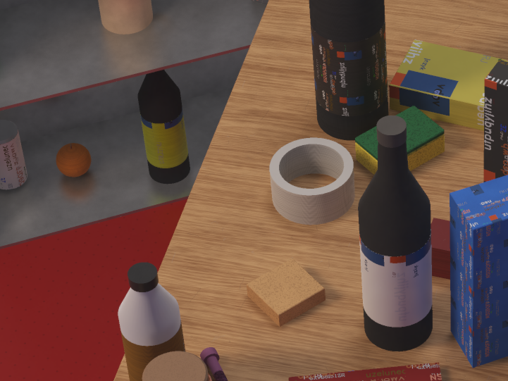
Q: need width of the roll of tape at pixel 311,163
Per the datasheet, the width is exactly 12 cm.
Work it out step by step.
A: Real size = 12.0 cm, as given
So the width is 12.0 cm.
